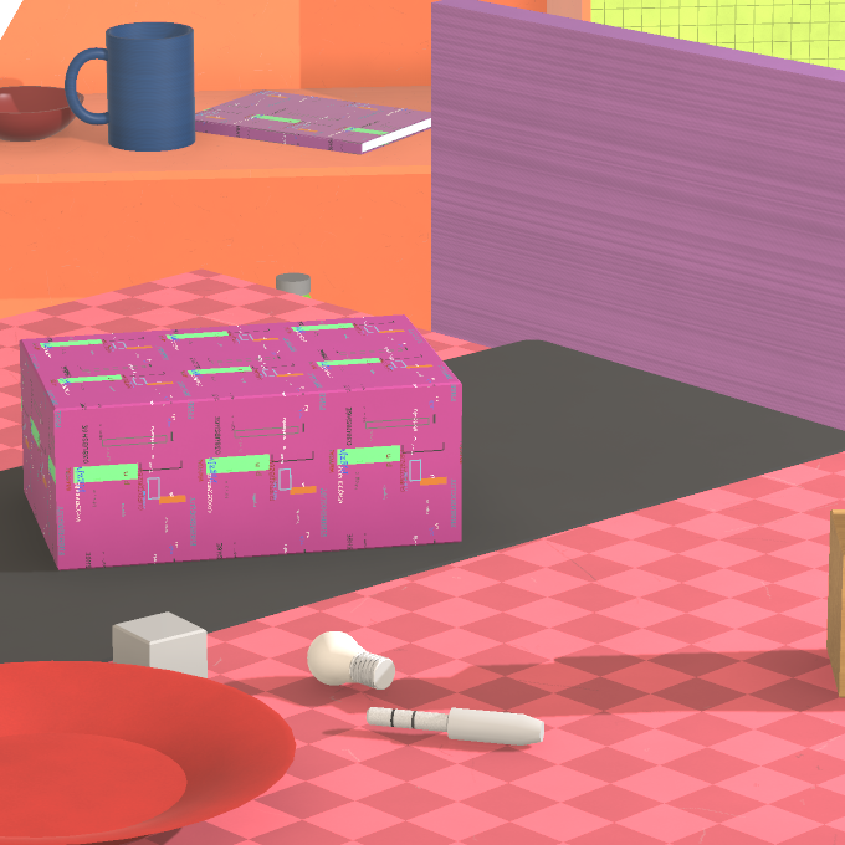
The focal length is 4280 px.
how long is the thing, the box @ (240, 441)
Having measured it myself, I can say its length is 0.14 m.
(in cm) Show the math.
Actual size = 14.0 cm, as given
Answer: 14.0 cm
